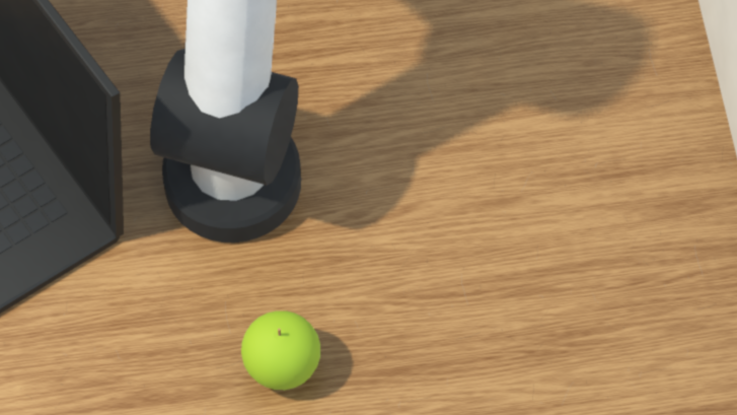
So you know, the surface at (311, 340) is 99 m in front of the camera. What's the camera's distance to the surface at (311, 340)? 99 m can't be right. It looks like about 1.78 m.
